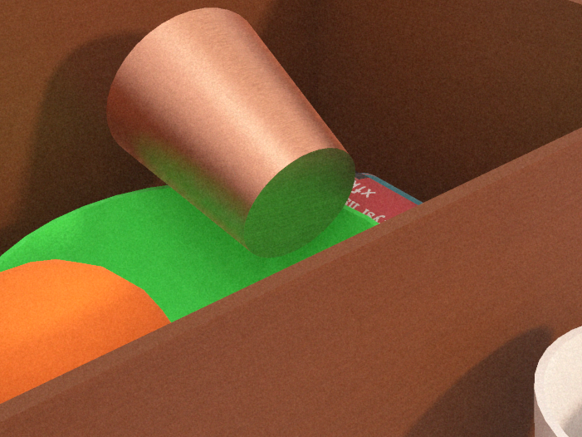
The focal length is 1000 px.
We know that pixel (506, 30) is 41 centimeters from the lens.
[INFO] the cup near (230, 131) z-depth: 37.4 centimeters
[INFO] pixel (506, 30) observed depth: 41 centimeters
